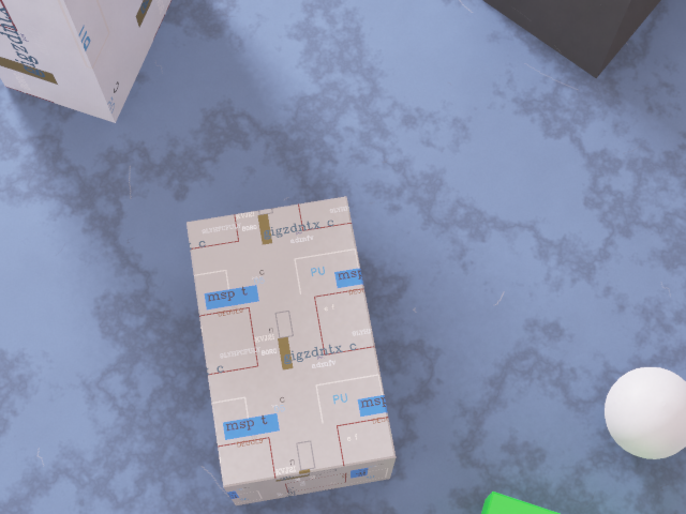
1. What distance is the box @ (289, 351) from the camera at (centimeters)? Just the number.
51.7
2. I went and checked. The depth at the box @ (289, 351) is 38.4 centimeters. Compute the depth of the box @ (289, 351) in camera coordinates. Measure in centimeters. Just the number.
38.4
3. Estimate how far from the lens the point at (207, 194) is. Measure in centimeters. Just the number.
45.3
